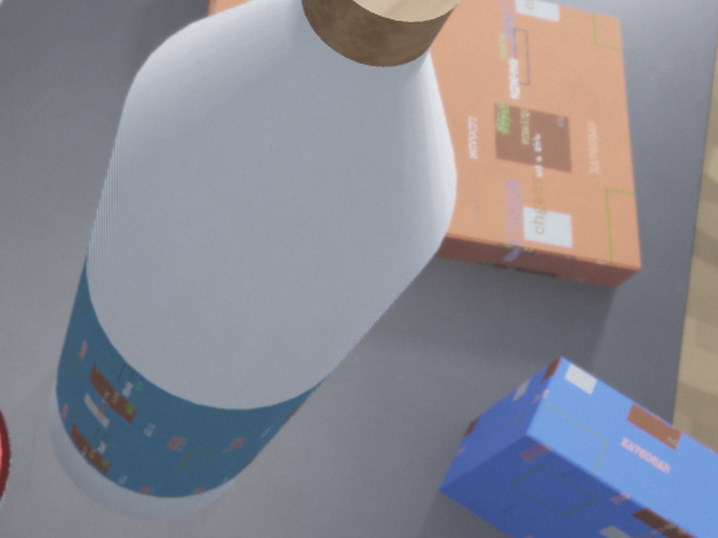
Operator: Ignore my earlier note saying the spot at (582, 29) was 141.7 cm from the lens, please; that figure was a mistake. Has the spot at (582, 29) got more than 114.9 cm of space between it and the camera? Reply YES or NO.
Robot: NO
